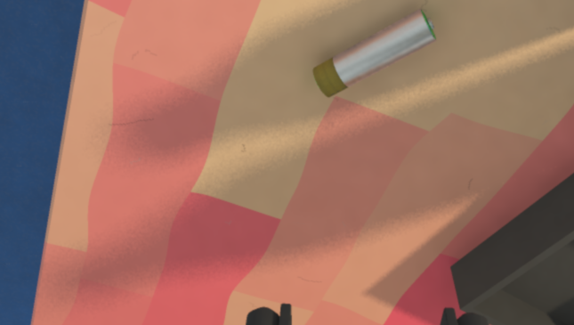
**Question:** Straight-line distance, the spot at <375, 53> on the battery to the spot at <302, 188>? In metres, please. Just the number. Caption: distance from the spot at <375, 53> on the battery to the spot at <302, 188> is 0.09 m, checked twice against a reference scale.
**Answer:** 0.09

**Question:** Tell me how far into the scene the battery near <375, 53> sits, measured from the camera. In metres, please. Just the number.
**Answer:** 0.214

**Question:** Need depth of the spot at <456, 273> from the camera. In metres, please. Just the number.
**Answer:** 0.303

